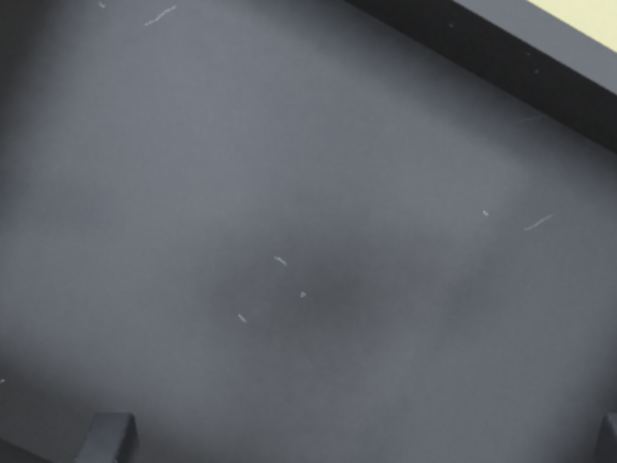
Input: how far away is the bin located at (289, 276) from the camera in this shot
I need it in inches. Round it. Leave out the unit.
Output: 9
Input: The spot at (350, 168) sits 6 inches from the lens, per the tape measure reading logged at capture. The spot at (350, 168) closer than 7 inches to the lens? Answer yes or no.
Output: yes
